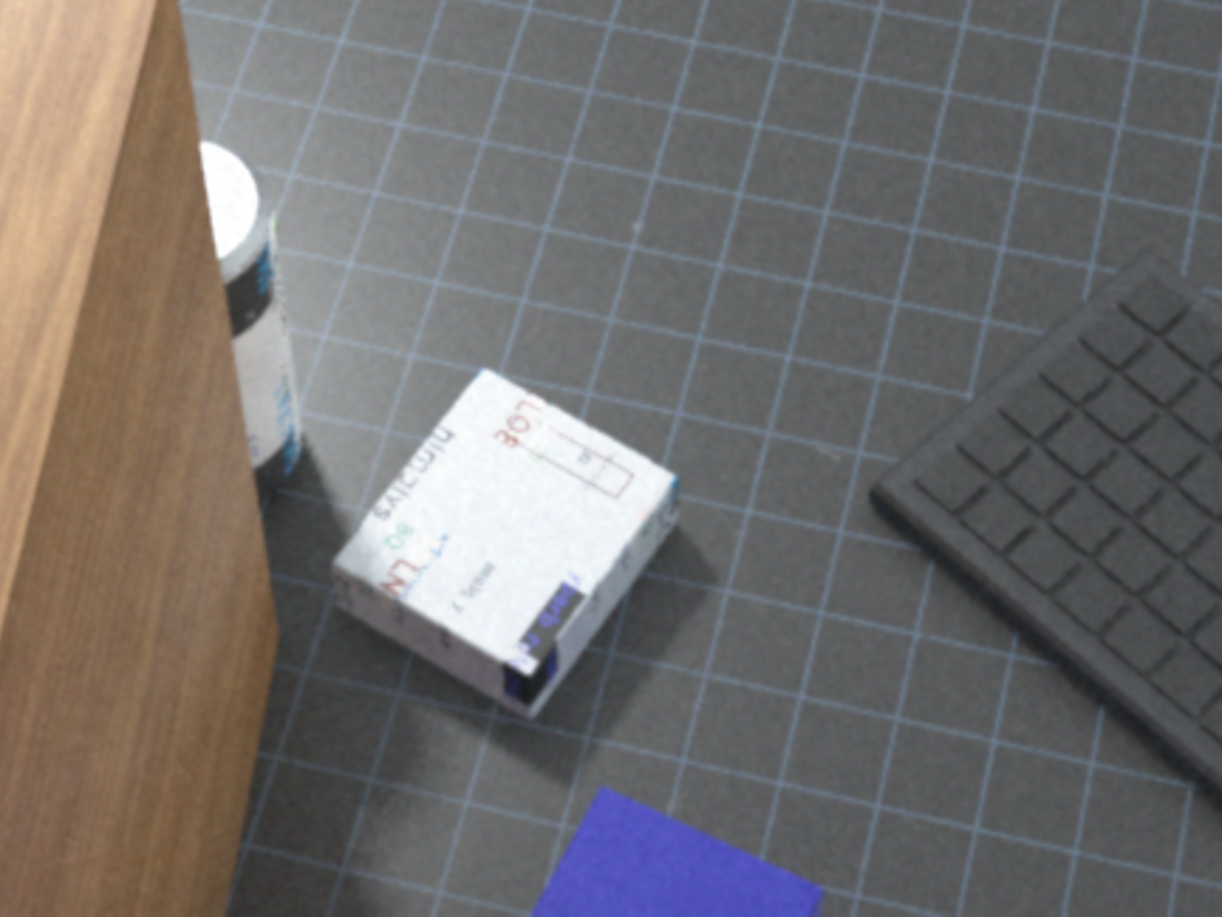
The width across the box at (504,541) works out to 7.5 centimetres.
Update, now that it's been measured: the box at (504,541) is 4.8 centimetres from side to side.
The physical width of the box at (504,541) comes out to 4.8 centimetres.
